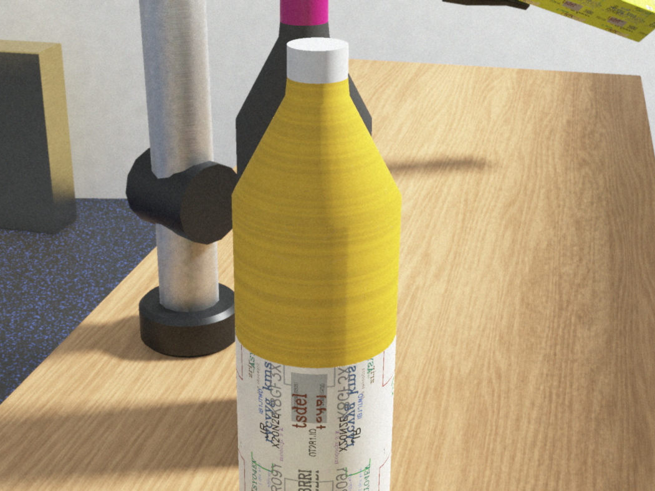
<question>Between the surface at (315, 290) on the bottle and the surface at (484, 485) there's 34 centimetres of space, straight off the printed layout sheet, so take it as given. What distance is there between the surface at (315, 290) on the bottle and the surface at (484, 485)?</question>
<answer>34 centimetres.</answer>
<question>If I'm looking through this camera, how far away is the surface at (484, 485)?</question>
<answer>Roughly 91.6 centimetres.</answer>
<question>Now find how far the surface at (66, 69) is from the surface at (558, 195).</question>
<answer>Roughly 363.5 centimetres.</answer>
